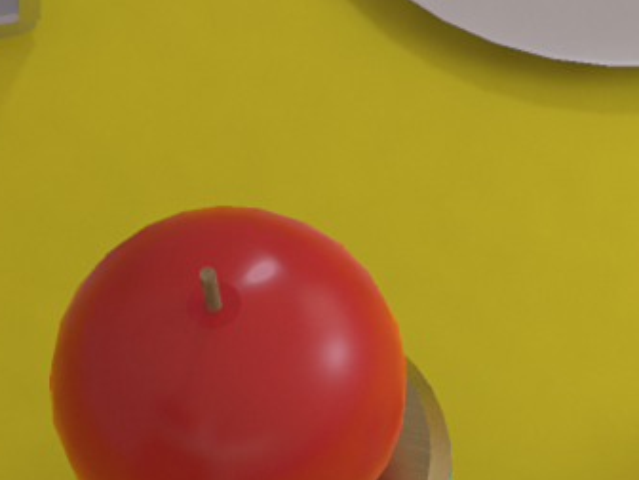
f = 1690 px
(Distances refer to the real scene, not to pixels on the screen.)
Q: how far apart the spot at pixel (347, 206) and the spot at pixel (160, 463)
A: Approximately 32.6 centimeters.
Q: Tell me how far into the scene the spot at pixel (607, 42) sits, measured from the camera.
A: About 60.8 centimeters from the camera.
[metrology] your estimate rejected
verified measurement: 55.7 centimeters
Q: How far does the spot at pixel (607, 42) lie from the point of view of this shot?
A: 55.7 centimeters, as you mentioned.
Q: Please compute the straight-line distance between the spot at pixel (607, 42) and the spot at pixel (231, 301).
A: 33.2 centimeters
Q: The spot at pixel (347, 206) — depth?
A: That's 54.4 centimeters.
